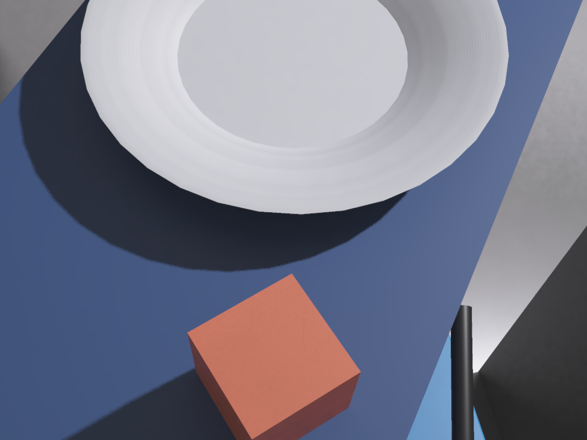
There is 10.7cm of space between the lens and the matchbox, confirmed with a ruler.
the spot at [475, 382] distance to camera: 186cm
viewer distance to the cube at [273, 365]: 21.3cm
